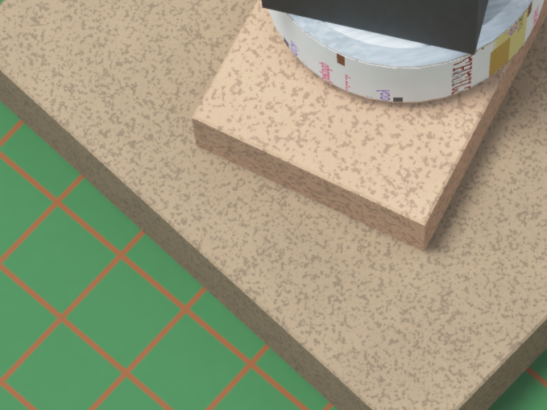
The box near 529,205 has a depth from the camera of 84 cm.
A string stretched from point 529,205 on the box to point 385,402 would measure 8 cm.
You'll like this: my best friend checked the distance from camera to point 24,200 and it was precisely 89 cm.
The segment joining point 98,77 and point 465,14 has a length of 14 cm.
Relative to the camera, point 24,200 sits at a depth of 89 cm.
